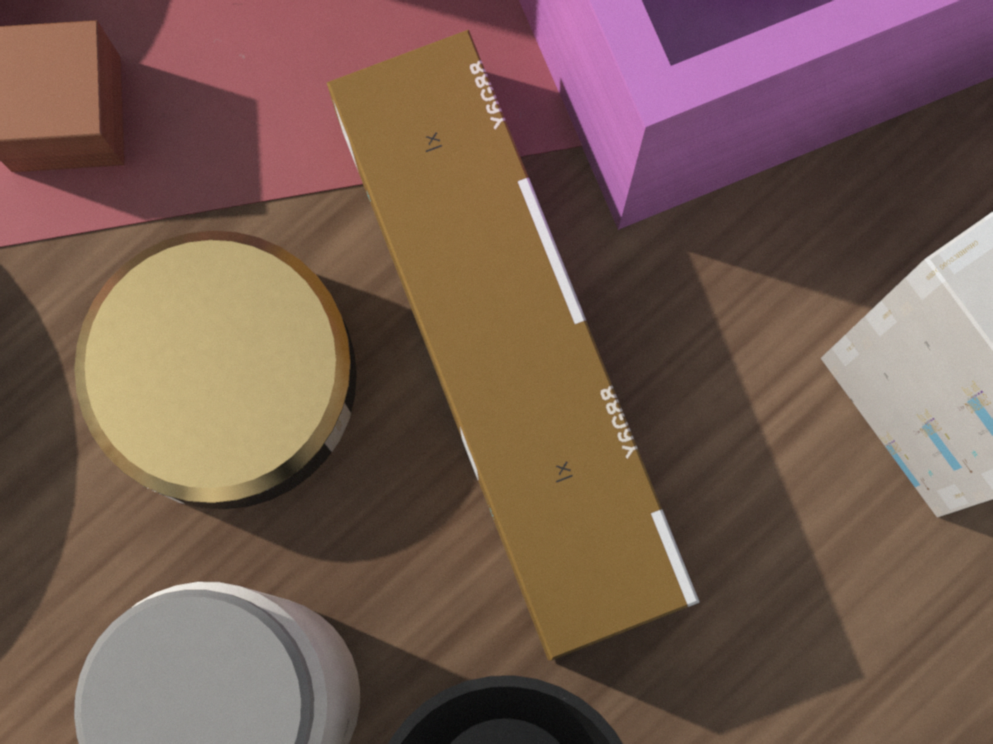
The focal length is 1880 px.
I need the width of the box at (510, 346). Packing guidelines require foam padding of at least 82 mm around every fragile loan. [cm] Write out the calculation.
Depth ≈ 57.1 cm
Edges: (436, 372), (582, 315)
Size in pixels = sqrt((582 - 436)^2 + (372 - 315)^2) = 157 px
Real size = depth * size in pixels / focal length = 57.1 * 157 / 1880 = 4.8 cm
